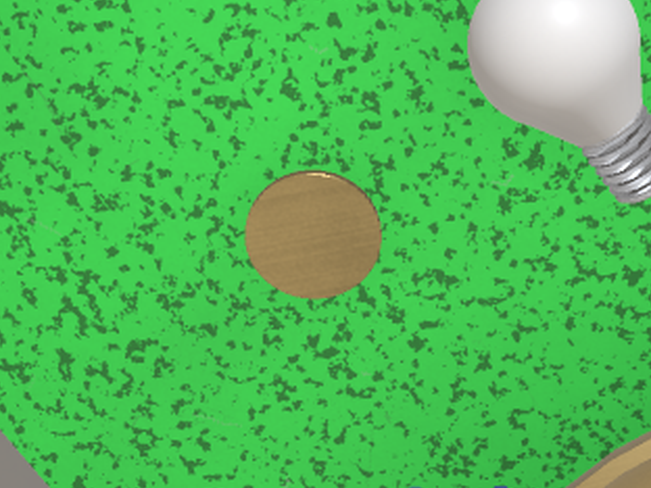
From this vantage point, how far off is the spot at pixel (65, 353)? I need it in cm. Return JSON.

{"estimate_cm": 20.1}

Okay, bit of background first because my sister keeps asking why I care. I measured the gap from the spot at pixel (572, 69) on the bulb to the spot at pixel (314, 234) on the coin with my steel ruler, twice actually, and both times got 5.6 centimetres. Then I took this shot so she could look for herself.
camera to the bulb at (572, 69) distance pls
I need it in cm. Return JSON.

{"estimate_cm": 15.2}

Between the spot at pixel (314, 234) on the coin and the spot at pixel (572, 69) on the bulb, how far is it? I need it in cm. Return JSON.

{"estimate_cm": 5.6}

